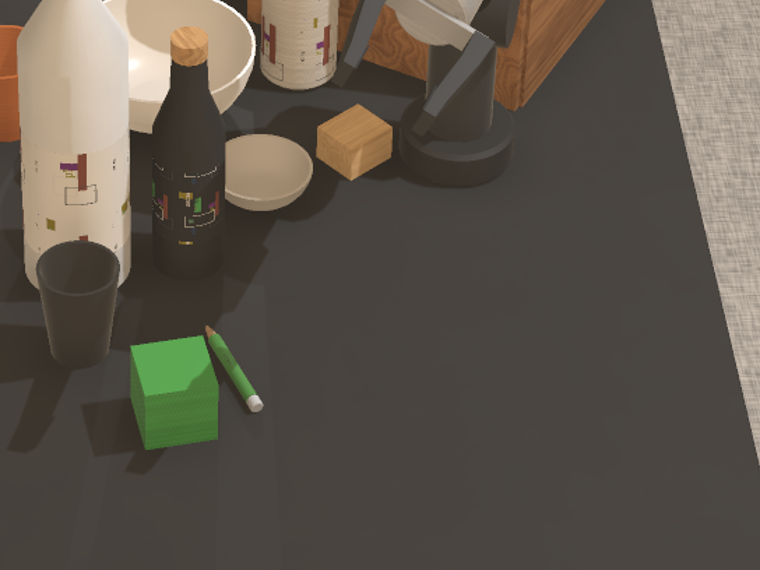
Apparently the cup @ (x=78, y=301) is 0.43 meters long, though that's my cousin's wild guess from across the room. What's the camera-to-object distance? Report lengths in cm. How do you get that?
Actual span ≈ 10.2 cm
Endpoints: (78, 240), (78, 368)
Span in pixels = 368 − 240 = 128 px
Focal length ≈ 3200 px
Distance from the camera = focal length × actual span / span in pixels = 3200 × 10.2 / 128 = 255.0 cm
